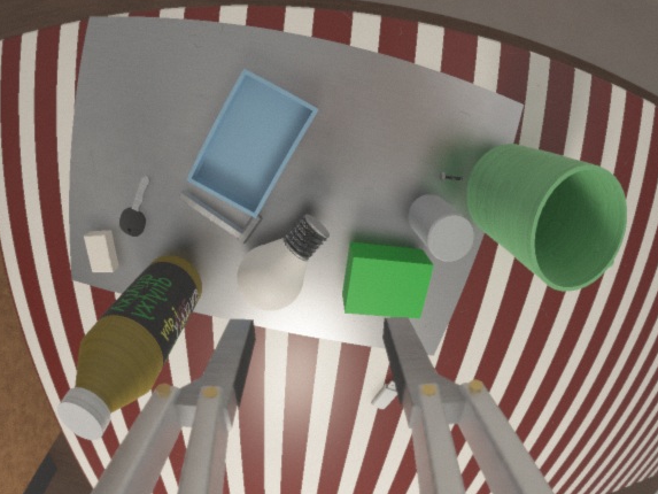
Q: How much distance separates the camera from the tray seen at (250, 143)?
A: 27.8cm
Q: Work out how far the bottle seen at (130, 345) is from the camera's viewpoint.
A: 19.8cm
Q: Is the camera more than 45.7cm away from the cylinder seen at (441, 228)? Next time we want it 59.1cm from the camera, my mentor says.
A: no
